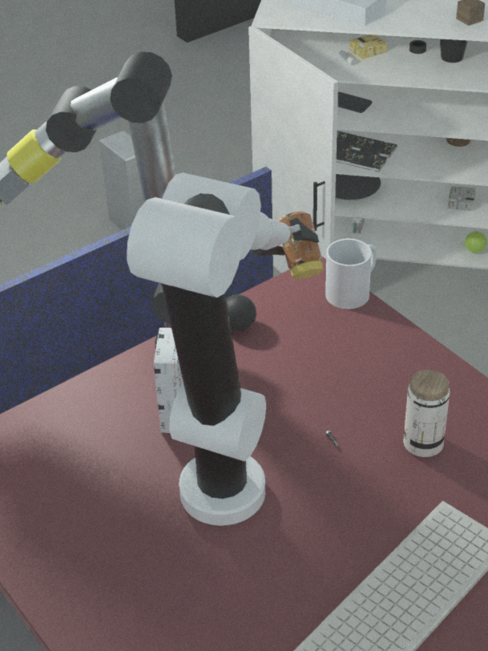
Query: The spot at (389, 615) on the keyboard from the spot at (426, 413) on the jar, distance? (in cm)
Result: 35cm
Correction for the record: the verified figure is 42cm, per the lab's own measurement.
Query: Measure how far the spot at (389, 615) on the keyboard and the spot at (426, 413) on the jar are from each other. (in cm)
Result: 42cm
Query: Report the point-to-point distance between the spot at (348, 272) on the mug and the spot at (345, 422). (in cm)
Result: 39cm
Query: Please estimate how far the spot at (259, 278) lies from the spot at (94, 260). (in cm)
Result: 57cm
